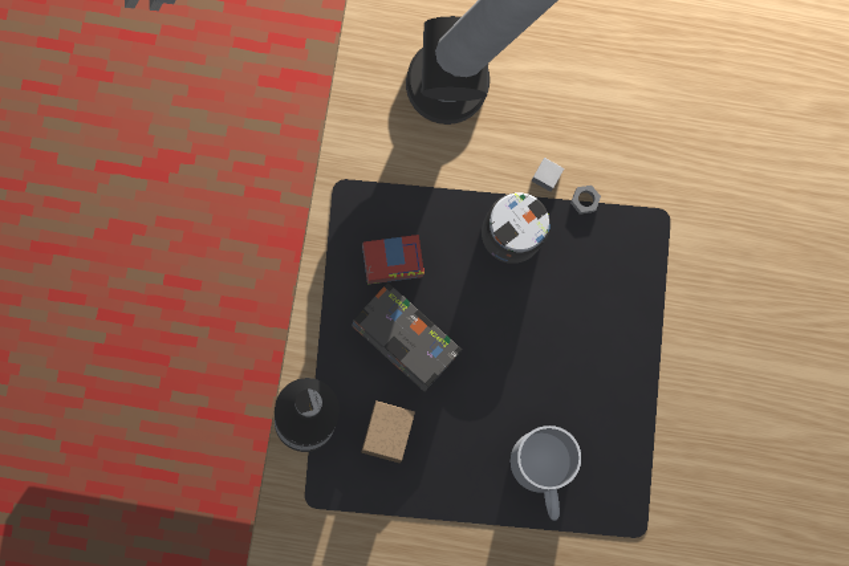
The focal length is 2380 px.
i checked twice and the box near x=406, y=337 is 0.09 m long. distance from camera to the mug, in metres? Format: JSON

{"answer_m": 2.2}

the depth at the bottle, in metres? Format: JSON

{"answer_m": 1.98}

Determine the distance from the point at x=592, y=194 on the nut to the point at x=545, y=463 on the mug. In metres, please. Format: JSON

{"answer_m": 0.25}

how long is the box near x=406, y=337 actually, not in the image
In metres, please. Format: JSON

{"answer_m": 0.09}

